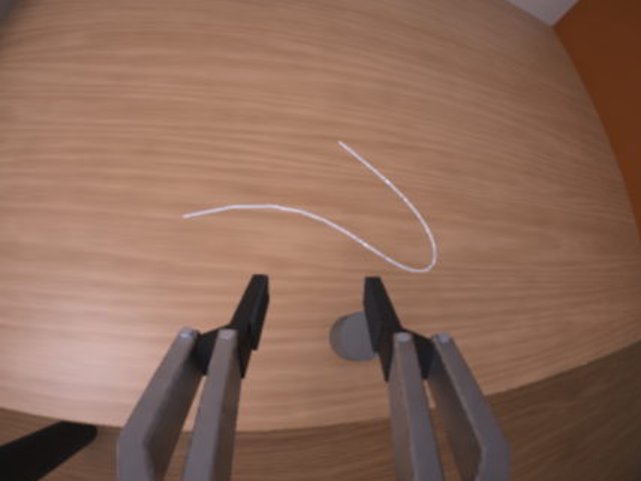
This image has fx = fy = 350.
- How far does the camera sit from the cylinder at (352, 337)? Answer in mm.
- 333 mm.
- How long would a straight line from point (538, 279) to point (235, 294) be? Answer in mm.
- 443 mm.
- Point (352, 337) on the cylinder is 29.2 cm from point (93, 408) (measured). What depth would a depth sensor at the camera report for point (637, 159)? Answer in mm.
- 697 mm.
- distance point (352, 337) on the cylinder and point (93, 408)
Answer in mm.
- 292 mm.
